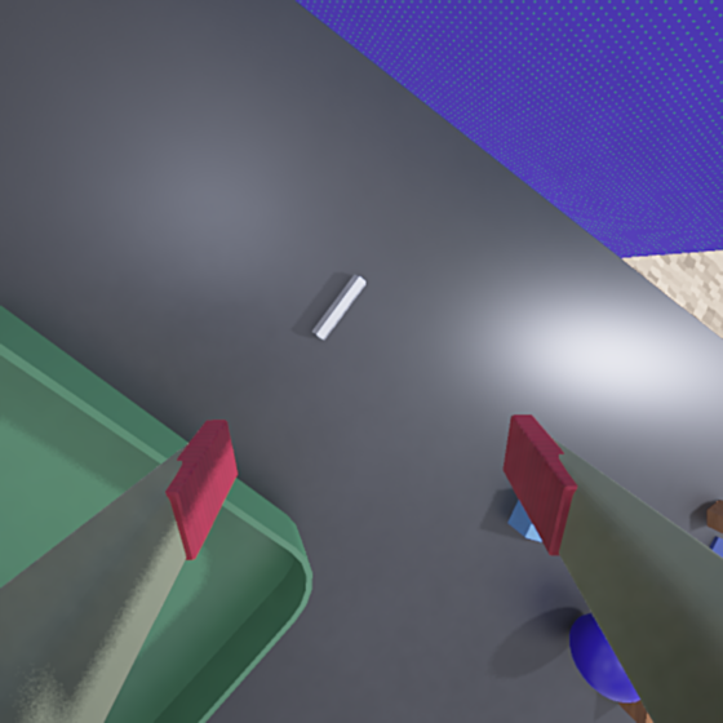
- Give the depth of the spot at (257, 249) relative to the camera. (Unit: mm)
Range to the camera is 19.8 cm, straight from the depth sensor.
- From what you told me, 198 millimetres.
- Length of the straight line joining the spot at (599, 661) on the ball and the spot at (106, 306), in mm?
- It comes to 486 millimetres.
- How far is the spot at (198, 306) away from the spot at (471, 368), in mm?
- Straight line: 190 millimetres.
